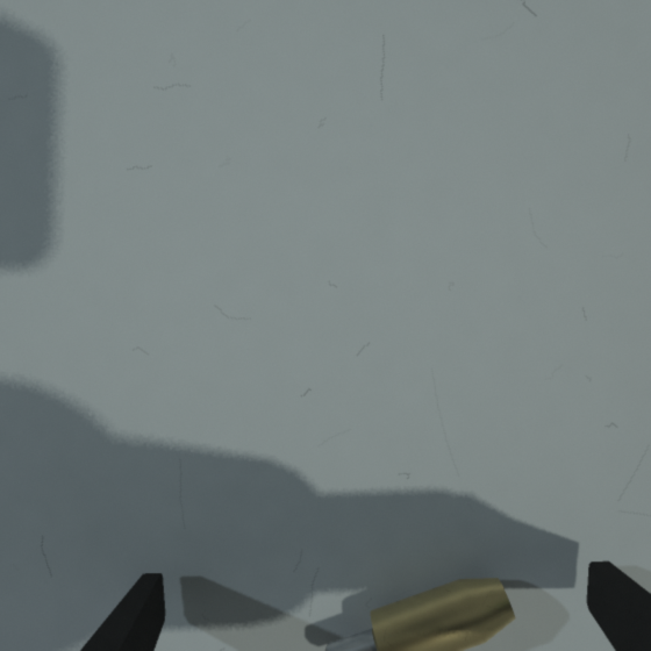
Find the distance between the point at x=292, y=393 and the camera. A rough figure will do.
10 cm.
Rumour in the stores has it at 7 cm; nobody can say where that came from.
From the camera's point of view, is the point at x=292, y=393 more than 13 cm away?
No.
